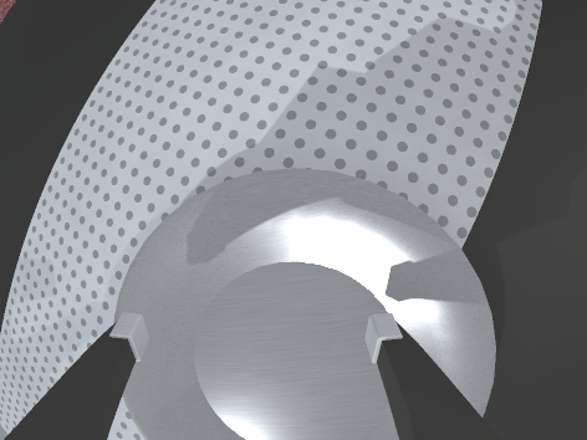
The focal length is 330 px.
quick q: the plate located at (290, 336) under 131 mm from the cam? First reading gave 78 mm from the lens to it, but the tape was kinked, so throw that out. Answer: No.
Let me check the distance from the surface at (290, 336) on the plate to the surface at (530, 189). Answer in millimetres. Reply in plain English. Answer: Looks like 152 mm.
